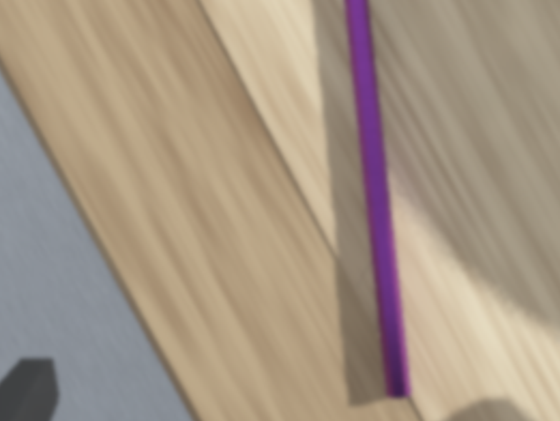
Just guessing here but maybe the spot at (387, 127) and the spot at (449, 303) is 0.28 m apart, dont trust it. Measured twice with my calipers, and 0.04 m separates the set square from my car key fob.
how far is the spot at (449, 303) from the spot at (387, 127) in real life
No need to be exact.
about 0.03 m
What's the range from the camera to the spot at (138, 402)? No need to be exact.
about 0.86 m
